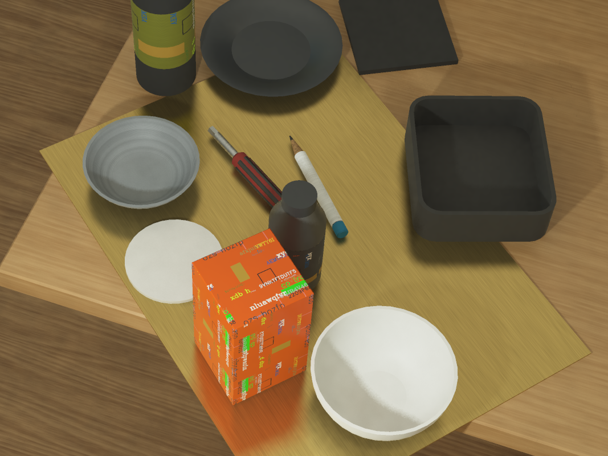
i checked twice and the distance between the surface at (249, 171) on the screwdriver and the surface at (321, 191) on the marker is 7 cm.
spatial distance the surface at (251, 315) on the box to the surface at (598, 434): 32 cm
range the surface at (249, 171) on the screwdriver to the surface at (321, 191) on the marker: 7 cm
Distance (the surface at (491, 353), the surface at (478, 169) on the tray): 20 cm
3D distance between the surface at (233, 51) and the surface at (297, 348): 38 cm
